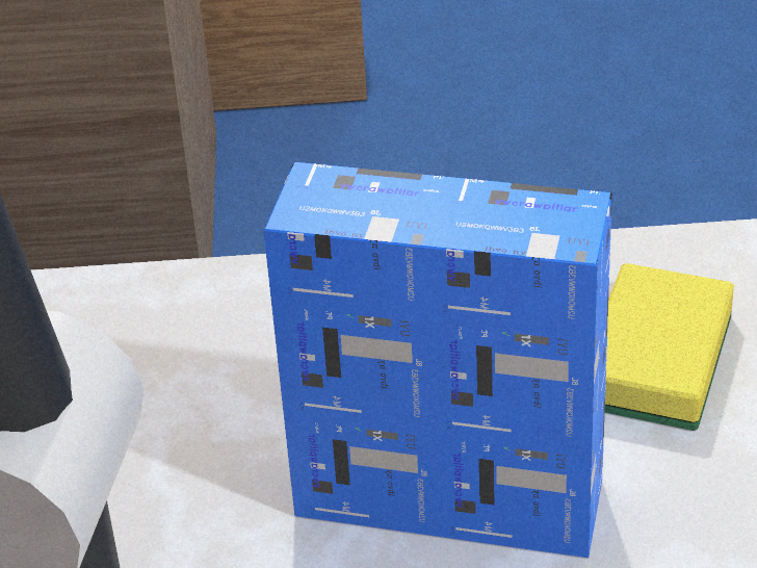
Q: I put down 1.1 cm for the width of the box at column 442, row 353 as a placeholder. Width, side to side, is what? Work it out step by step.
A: Distance from the camera ~ 91.5 cm
Opposite edges: (275, 343), (605, 375)
Apparent size = sqrt((605 - 275)**2 + (375 - 343)**2) = 332 px
Focal length ~ 1810 px
Physical size = distance from the camera * apparent size / focal length = 91.5 * 332 / 1810 = 16.8 cm
